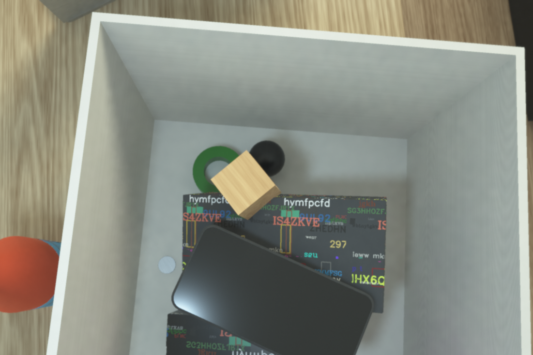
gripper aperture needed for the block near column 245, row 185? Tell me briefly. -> The width of the block near column 245, row 185 is 3.5 centimeters.
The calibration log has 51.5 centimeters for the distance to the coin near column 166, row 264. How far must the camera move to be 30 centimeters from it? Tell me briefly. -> That would be 21.5 centimeters.
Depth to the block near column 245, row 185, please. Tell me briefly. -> The camera is separated from the block near column 245, row 185 by 36.2 centimeters.
